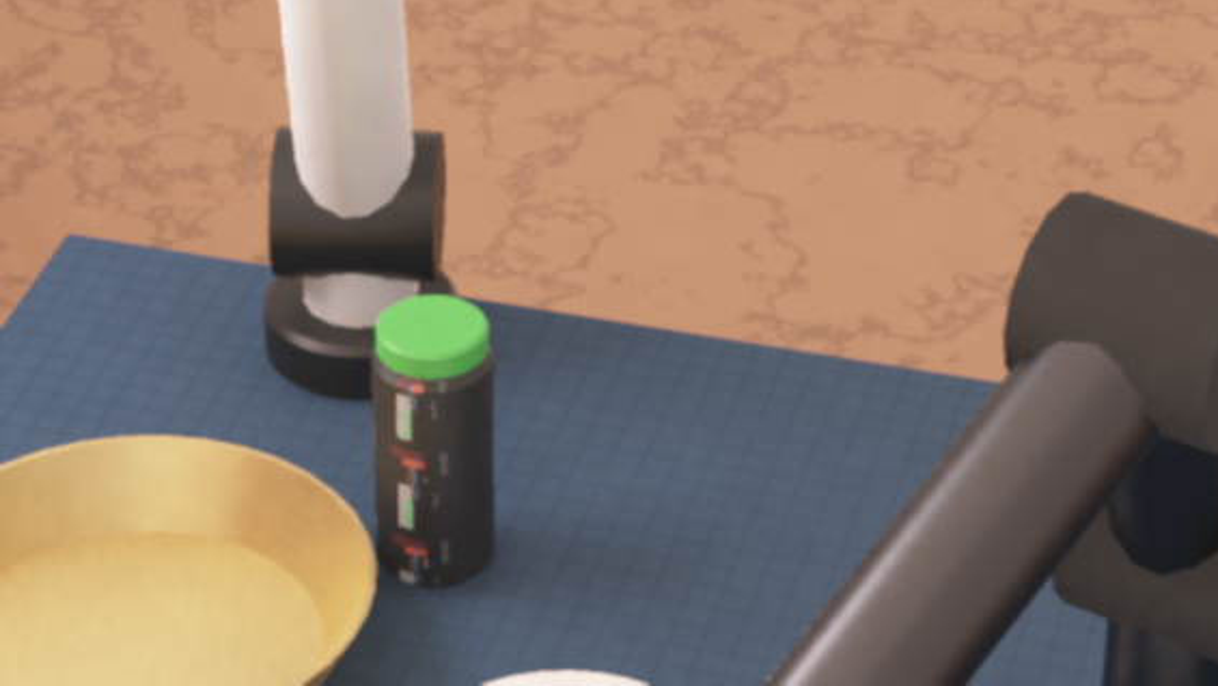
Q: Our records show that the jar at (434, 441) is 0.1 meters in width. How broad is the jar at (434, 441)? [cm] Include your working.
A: Physical size: about 10.0 cm (your figure)
There's nothing to calculate: the width is 10.0 cm.
